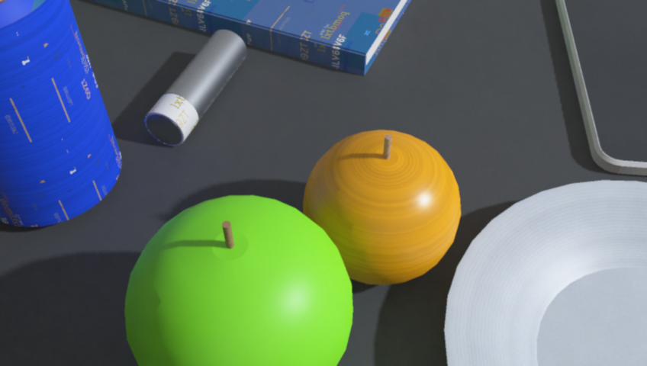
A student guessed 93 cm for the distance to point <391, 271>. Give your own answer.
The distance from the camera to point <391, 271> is 23 cm.
